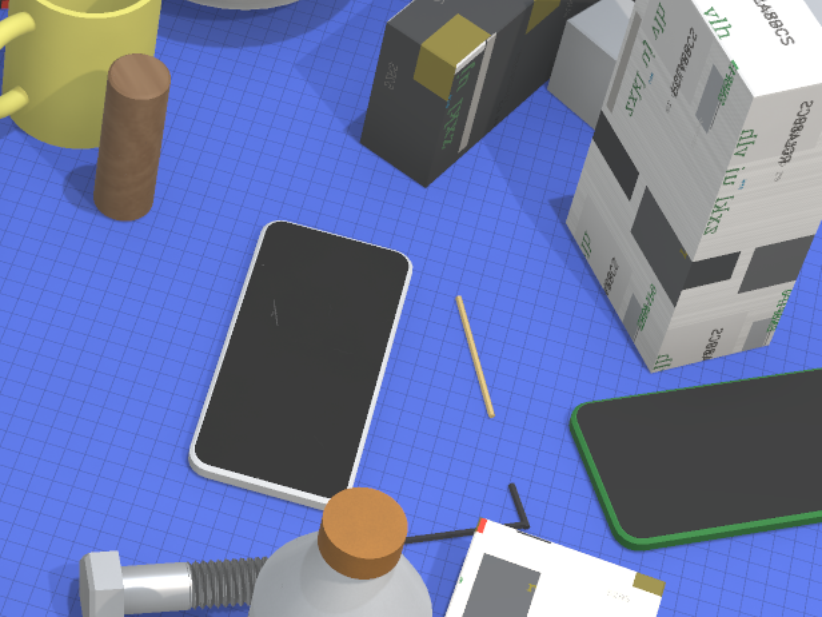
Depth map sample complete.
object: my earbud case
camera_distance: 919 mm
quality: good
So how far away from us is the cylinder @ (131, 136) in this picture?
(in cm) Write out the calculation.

Physical span ≈ 2.7 cm
Endpoints: (100, 132), (160, 141)
Span in pixels = √((160 − 100)² + (141 − 132)²) = 61 px
Focal length ≈ 2840 px
Depth = focal length × physical span ÷ span in pixels = 2840 × 2.7 ÷ 61 = 125.7 cm
